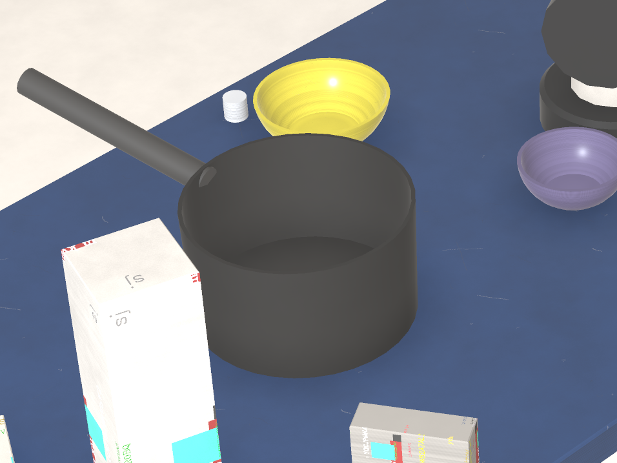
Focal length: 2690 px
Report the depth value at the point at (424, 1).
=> 2.3 m
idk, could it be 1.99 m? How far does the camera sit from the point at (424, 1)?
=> 2.3 m
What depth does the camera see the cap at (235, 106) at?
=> 2.16 m
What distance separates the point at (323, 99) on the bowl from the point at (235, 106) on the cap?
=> 0.07 m
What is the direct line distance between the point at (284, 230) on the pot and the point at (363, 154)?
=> 0.1 m
